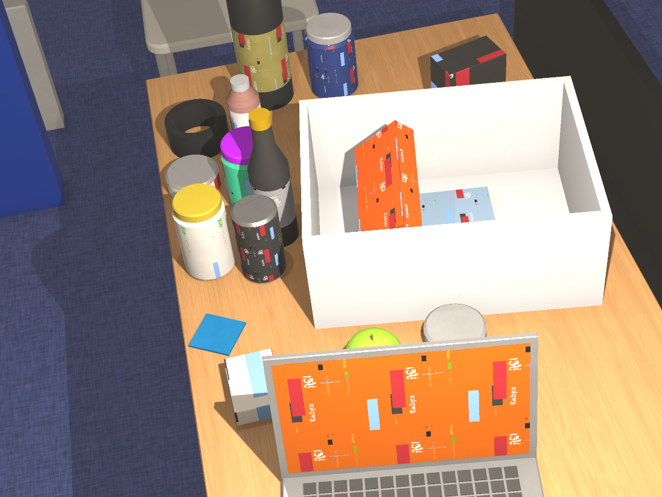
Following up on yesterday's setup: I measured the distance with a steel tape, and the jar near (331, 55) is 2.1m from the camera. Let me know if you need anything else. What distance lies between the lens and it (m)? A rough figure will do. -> 2.1m
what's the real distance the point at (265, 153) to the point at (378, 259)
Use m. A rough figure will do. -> About 0.3m
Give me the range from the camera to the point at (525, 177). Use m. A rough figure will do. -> About 2m
